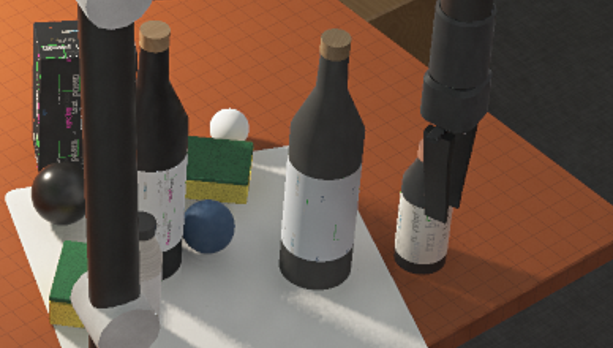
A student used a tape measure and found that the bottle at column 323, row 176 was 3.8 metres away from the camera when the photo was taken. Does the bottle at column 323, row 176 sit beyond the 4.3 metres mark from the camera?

no

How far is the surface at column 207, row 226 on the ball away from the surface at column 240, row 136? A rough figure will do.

about 0.2 metres

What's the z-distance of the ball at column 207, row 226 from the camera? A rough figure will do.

about 3.9 metres

